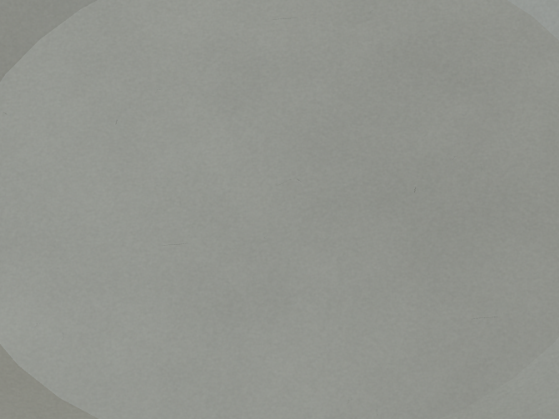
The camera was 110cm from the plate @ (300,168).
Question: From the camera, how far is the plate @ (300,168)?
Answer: 110cm.

